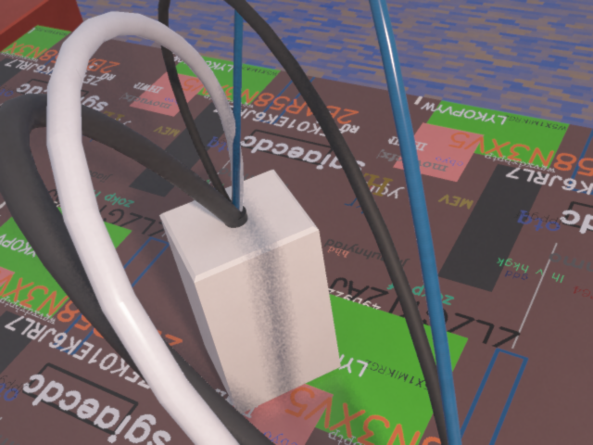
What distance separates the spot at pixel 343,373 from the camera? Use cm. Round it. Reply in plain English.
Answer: It's roughly 47 cm from the lens.
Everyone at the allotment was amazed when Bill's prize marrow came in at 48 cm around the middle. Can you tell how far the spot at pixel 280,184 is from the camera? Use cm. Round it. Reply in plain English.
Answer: The depth is 42 cm.
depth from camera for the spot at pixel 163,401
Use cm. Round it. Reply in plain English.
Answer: The depth is 13 cm.
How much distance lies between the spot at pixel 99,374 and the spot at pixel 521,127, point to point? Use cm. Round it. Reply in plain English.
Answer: My estimate is 37 cm.
